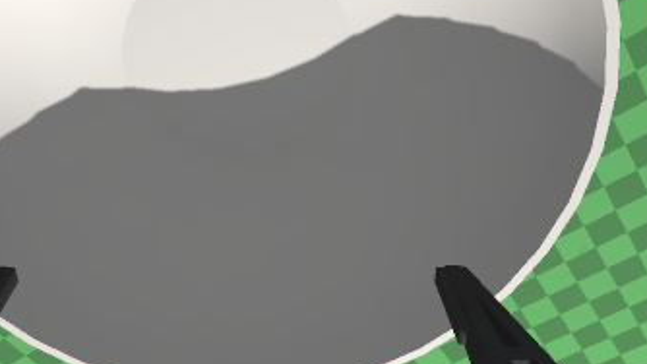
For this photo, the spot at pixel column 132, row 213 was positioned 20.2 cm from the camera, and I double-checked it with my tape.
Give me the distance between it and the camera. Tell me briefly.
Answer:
According to the information above, 20.2 cm.
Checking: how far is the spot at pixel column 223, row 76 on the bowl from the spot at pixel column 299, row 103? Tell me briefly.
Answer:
I get 2.6 cm.
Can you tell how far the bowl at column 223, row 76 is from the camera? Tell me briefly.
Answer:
That's 18.9 cm.
